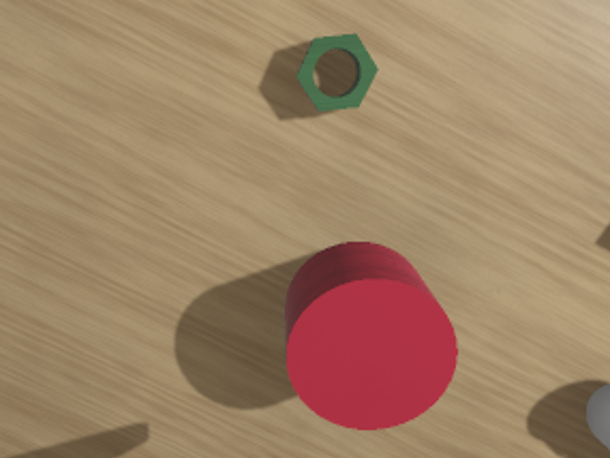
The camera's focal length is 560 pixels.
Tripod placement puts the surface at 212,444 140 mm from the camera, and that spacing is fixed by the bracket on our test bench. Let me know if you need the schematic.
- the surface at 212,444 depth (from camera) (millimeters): 140
